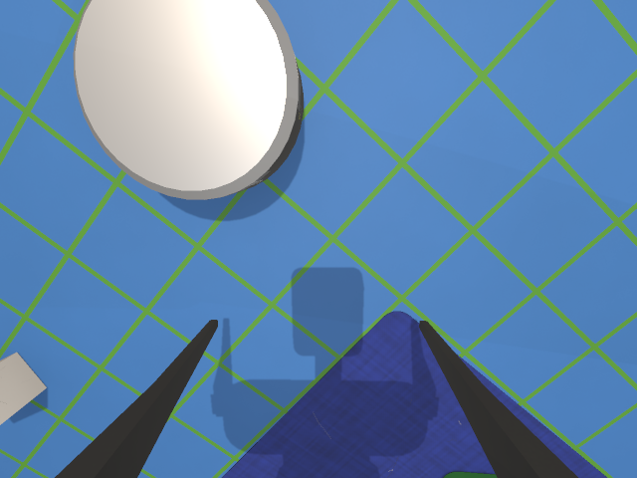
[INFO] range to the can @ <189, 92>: 4.2 inches.
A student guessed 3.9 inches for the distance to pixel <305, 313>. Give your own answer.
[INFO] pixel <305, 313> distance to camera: 6.6 inches.
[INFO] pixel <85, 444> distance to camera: 7.6 inches.
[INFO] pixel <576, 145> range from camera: 5.6 inches.
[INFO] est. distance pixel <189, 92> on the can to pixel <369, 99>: 3.1 inches.
